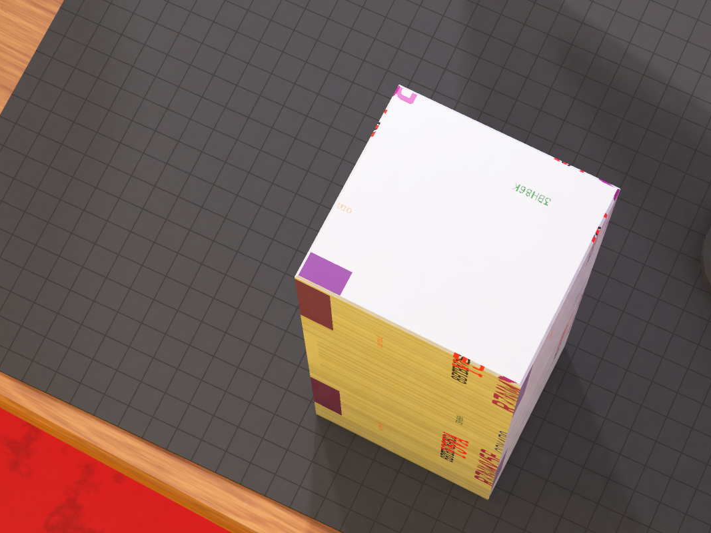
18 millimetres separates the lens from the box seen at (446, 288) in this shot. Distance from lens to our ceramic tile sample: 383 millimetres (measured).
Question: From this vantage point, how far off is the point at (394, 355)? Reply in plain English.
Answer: 600 millimetres from the camera.

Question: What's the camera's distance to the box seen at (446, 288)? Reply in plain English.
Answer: About 569 millimetres, going by the photo. Is 18 millimetres a typo?

